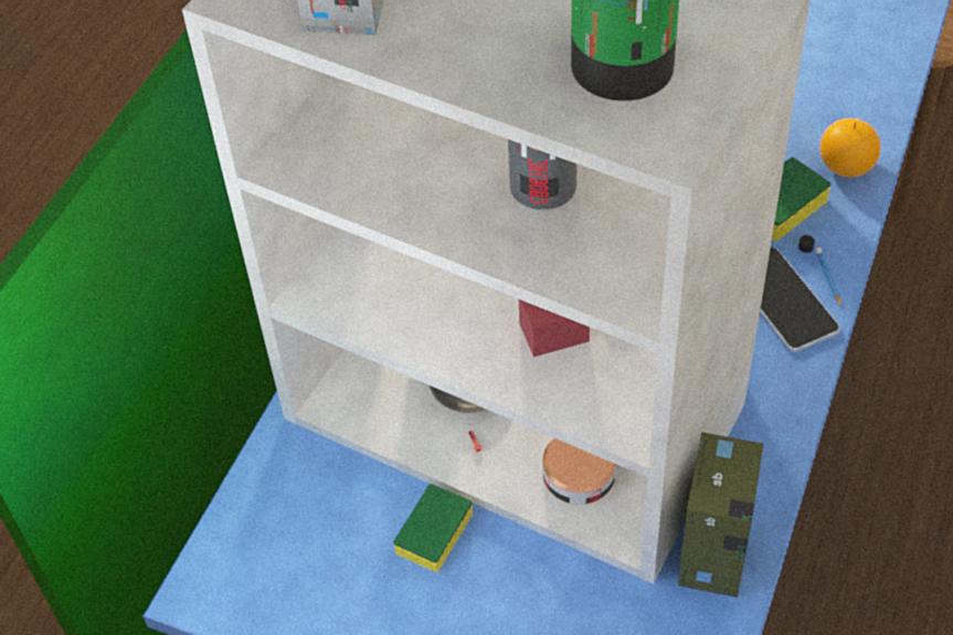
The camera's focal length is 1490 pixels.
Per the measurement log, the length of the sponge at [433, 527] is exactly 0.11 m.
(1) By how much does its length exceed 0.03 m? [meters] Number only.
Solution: 0.08
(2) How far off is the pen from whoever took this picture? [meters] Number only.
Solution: 2.35
